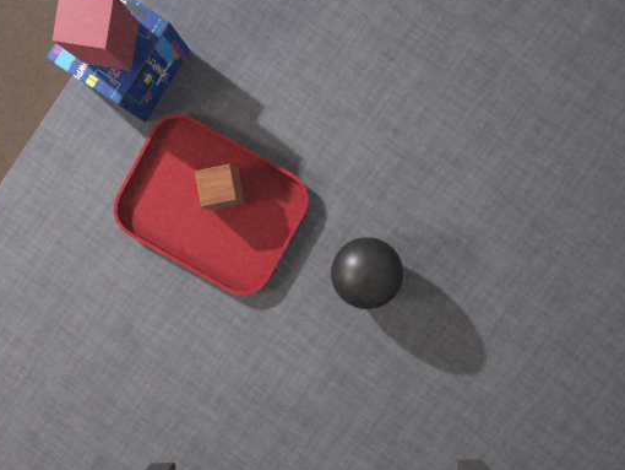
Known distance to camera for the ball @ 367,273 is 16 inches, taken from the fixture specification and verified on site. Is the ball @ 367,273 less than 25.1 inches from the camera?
Yes.
